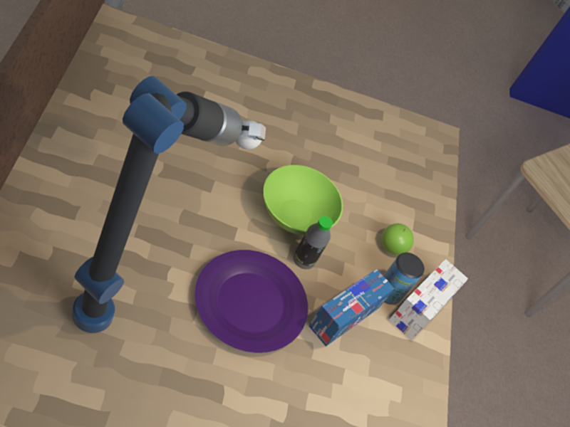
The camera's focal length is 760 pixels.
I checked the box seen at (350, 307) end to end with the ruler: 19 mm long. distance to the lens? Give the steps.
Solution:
19 mm can't be right, so I'll go by the picture.
True size ~ 19.2 cm
Opposite edges: (314, 333), (387, 280)
Size in pixels = sqrt((387 - 314)**2 + (333 - 280)**2) = 90 px
Depth = focal length * true size / size in pixels = 760 * 19.2 / 90 = 162.1 cm
